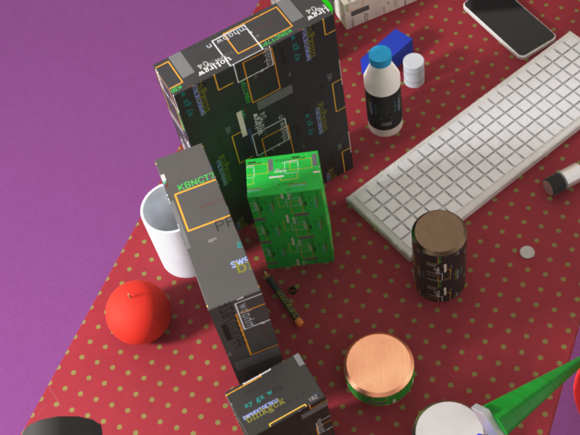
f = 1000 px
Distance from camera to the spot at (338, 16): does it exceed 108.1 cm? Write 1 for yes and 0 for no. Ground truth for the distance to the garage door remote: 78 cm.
1
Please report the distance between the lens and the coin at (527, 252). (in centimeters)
129 cm
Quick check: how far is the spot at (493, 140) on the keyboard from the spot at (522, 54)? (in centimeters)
17 cm
